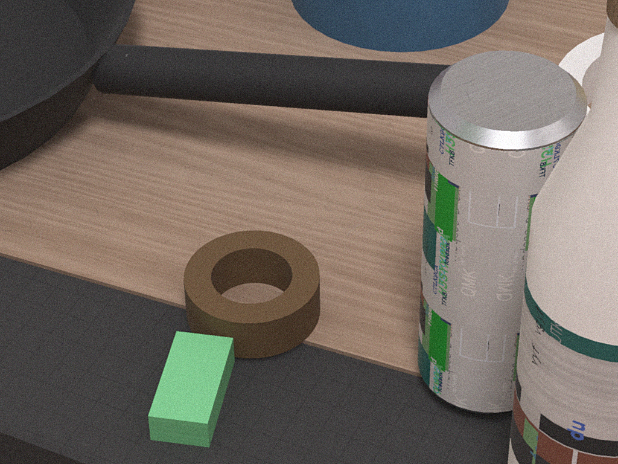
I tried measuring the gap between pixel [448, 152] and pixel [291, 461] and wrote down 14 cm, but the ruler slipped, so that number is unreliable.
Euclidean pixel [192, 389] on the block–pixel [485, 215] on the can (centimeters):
13.7
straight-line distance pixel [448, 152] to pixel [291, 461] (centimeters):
13.7
